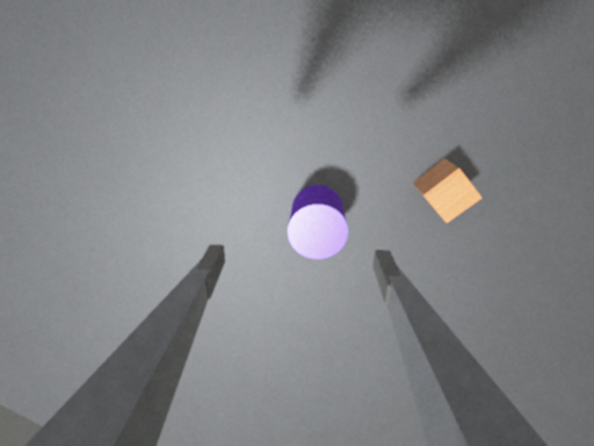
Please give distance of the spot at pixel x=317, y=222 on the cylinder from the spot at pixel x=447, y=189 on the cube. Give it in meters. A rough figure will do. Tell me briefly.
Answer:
I get 0.08 m.
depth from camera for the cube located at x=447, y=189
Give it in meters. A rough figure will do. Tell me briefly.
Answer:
About 0.21 m.
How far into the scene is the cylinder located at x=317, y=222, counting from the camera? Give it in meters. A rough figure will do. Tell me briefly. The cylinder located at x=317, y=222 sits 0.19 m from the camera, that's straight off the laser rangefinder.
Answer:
Depth: 0.19 m.
